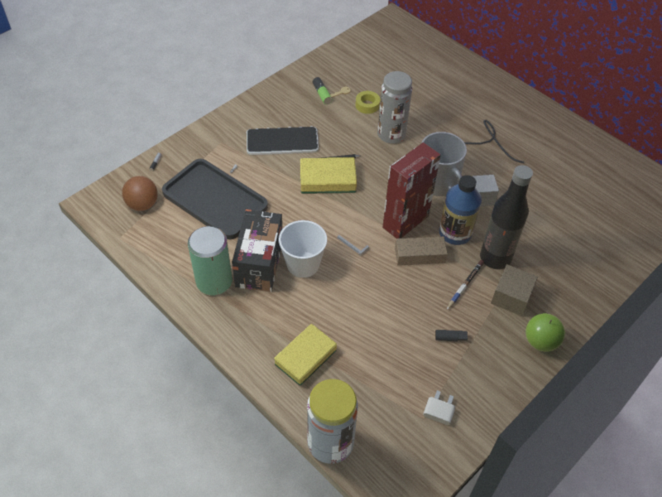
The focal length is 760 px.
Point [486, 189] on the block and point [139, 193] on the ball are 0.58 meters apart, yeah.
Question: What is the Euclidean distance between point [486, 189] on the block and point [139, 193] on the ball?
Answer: 0.58 meters

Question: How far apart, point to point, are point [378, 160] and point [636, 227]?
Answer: 0.46 meters

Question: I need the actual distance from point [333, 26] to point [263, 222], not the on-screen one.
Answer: 1.82 meters

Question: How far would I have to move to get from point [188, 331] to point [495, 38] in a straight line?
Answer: 0.84 meters

